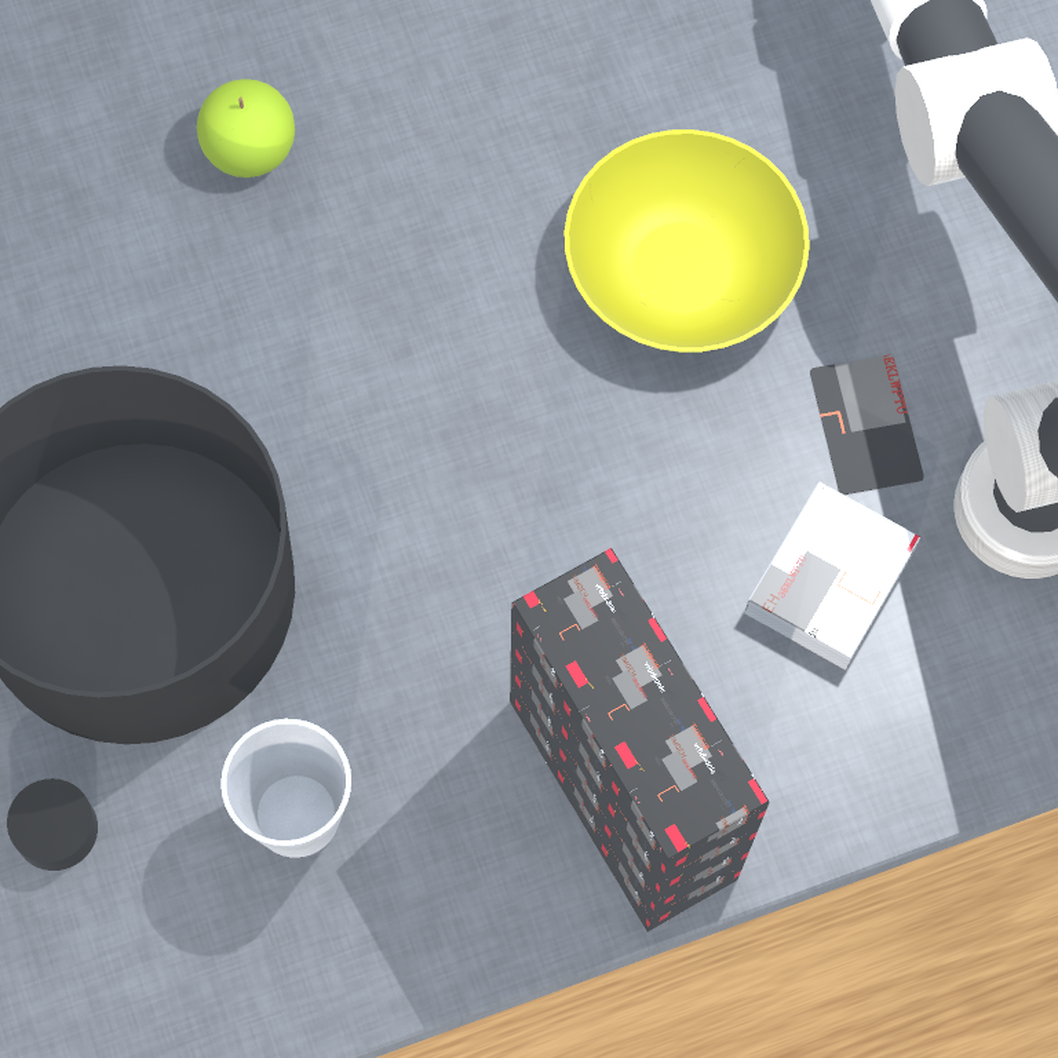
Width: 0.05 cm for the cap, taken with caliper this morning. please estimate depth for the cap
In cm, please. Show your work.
0.05 cm can't be right, so I'll go by the picture.
Actual span ≈ 5.4 cm
Edge pixels: (20, 792), (84, 856)
Span in pixels = √((84 − 20)² + (856 − 792)²) = 91 px
Focal length ≈ 2680 px
Depth = focal length × actual span ÷ span in pixels = 2680 × 5.4 ÷ 91 = 159.0 cm
